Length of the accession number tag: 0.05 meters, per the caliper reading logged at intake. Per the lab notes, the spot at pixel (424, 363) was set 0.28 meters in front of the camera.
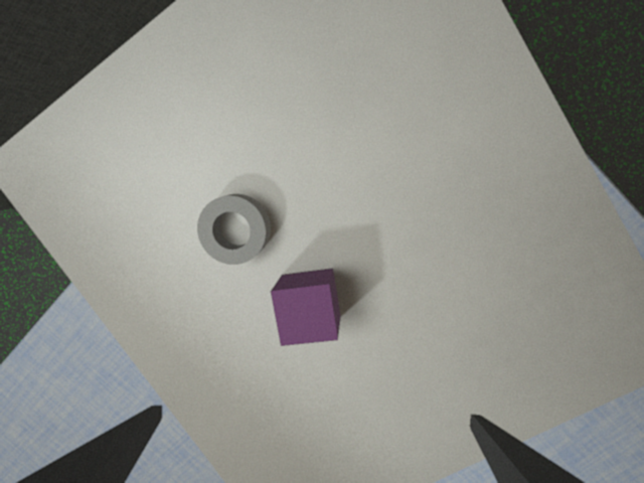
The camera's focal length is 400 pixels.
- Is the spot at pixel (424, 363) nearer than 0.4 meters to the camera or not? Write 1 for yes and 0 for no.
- 1
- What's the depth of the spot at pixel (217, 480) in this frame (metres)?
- 0.32 meters.
